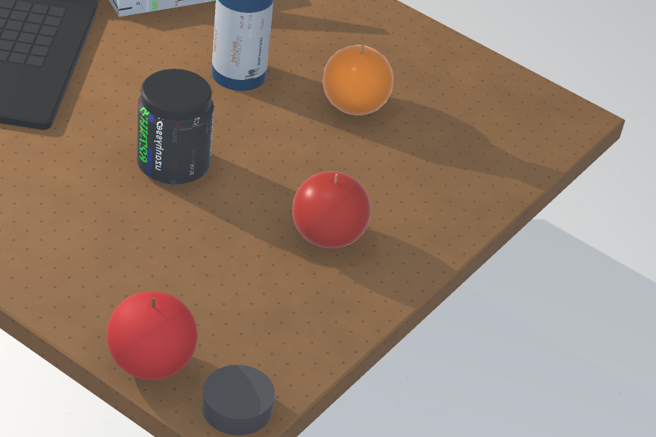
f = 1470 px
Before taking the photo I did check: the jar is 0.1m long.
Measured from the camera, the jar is 1.3m away.
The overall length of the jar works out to 0.1m.
